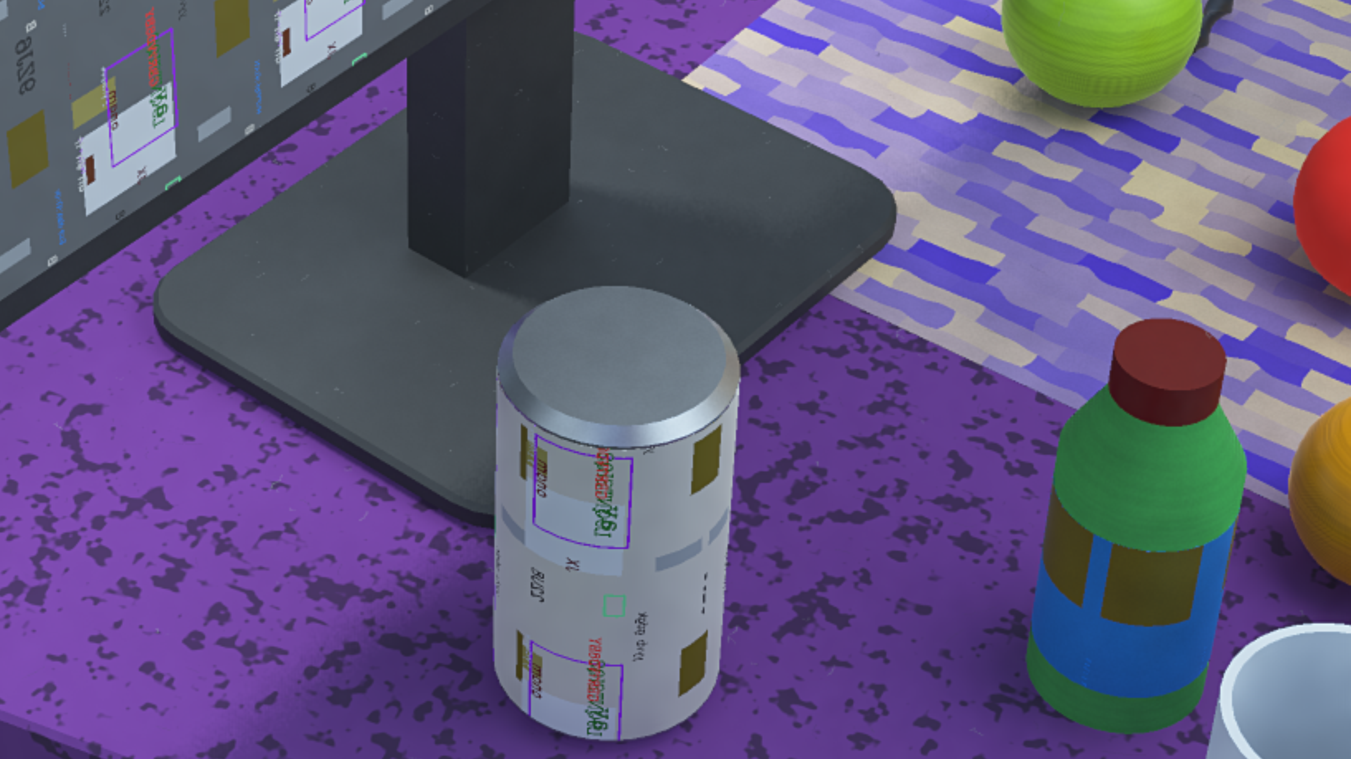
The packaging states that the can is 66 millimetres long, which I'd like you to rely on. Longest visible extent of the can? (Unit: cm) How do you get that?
Physical span ≈ 6.6 cm, as given
No estimate is needed, so the answer is 6.6 cm.
